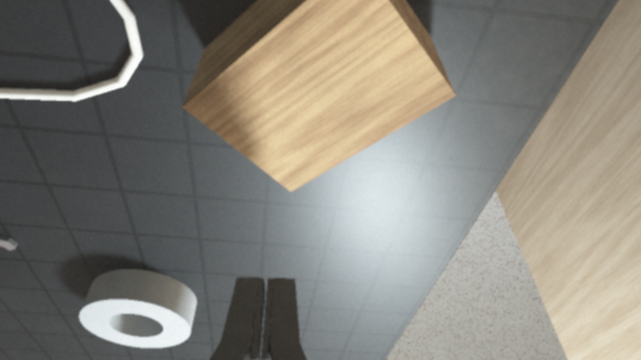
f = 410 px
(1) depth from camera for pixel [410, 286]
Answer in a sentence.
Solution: Pixel [410, 286] sits about 24.8 cm away.
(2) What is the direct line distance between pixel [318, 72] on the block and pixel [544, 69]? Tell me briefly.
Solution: Somewhere around 8.7 cm.
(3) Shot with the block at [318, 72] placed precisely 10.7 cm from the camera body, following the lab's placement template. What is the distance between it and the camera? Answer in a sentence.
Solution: The depth is 10.7 cm.
